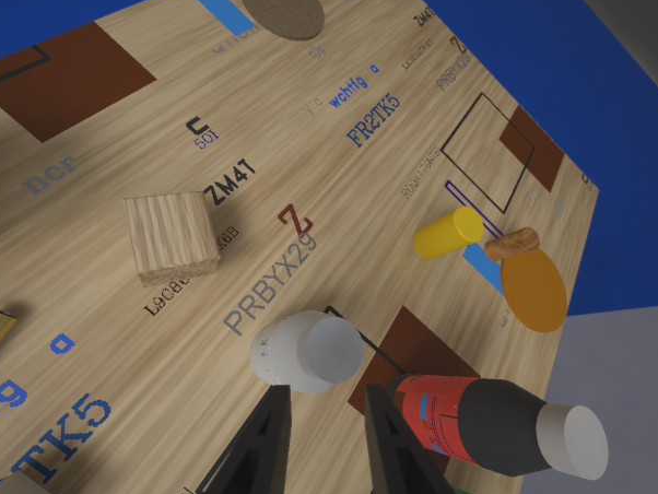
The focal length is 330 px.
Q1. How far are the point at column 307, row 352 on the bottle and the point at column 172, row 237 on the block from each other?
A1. about 4.1 in

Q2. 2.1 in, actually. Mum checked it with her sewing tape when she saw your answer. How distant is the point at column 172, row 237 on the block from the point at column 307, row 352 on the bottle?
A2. 2.1 in

